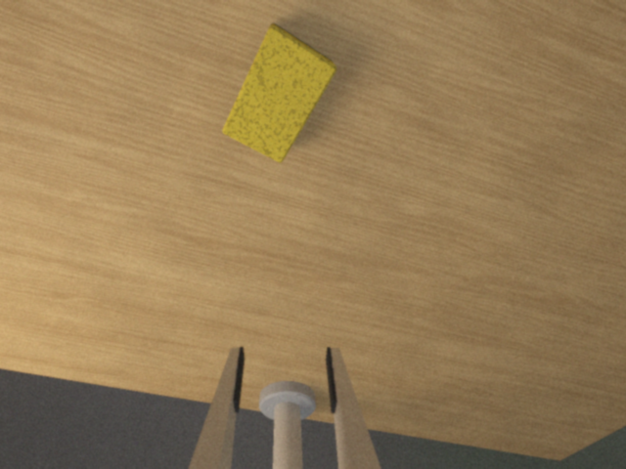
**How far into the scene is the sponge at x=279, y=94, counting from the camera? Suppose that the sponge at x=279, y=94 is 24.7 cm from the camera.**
24.7 cm

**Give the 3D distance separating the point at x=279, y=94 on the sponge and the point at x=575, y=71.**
23.4 cm

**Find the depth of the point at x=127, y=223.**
33.1 cm

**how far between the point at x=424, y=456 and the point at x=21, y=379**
233.2 cm

